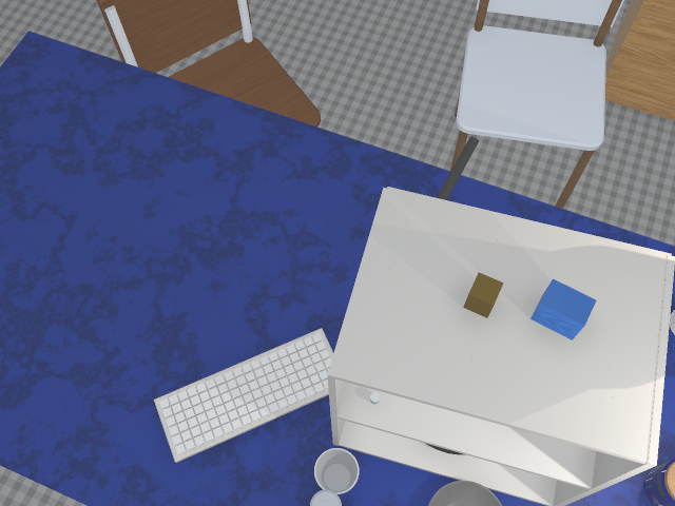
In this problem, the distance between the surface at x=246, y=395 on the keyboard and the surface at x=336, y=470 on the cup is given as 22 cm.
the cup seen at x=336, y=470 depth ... 131.1 cm
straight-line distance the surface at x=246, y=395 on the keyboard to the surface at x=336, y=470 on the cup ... 22 cm
